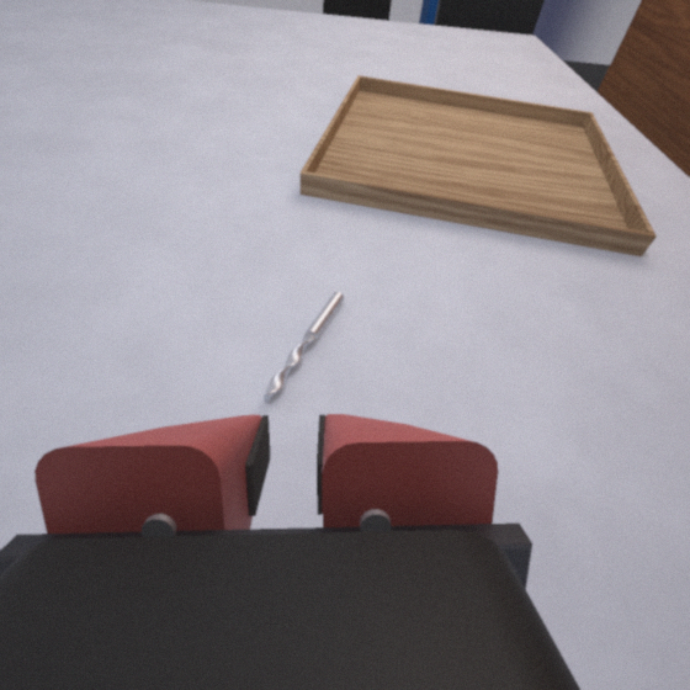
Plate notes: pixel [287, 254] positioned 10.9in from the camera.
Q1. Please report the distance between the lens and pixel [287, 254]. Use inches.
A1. 10.9in

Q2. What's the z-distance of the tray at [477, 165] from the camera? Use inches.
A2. approximately 14.9in

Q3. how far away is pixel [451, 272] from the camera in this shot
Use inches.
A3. approximately 10.9in

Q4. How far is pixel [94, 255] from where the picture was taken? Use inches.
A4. approximately 10.3in

